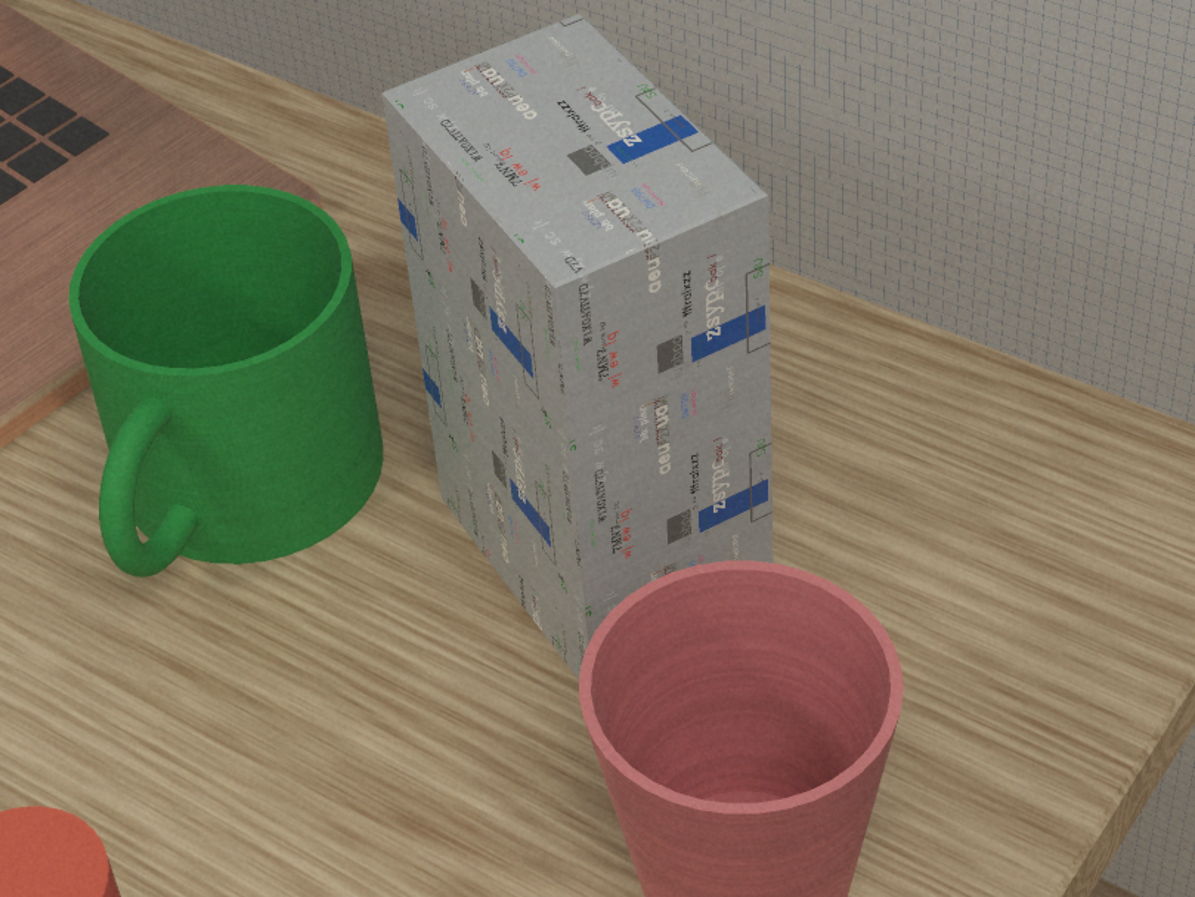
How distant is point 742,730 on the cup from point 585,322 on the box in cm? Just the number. 12.8
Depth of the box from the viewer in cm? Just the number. 61.5
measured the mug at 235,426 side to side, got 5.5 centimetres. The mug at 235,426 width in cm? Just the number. 5.5
